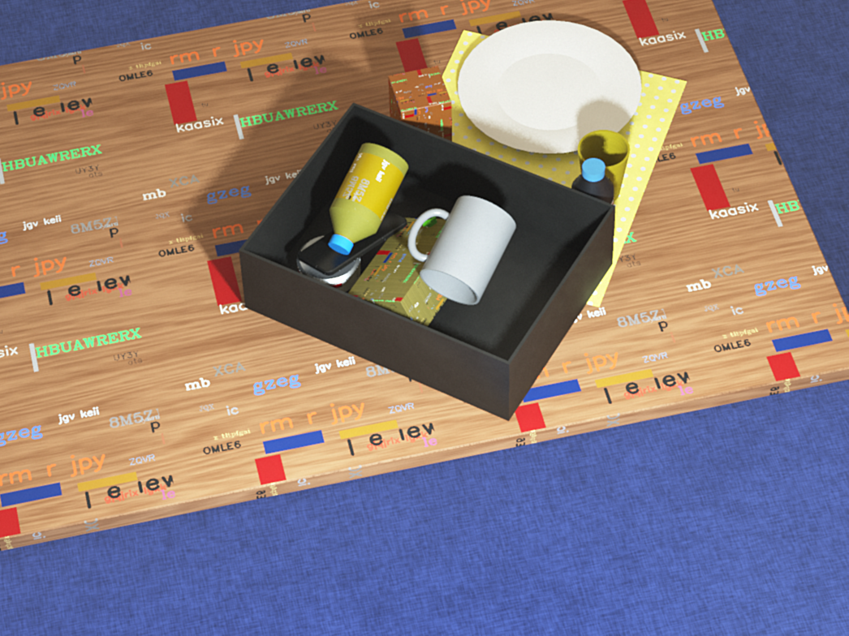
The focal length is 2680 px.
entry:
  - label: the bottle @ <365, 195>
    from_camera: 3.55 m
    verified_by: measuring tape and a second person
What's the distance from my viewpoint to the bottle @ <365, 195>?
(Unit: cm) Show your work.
Distance ≈ 355.0 cm (as stated)
There's nothing to calculate: the depth is 355.0 cm.
